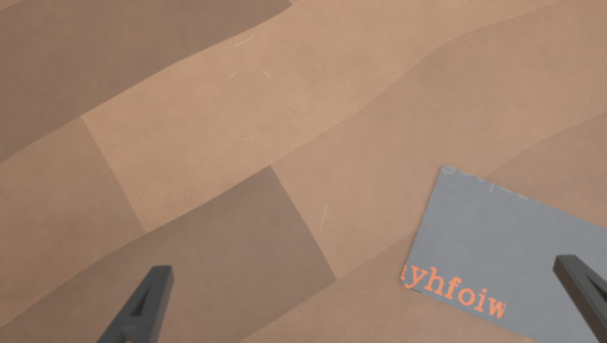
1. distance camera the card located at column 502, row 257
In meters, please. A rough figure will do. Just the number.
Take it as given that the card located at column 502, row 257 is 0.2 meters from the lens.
0.2
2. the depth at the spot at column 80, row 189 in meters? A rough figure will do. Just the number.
0.2
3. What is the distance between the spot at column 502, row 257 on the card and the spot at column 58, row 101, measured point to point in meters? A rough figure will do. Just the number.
0.18
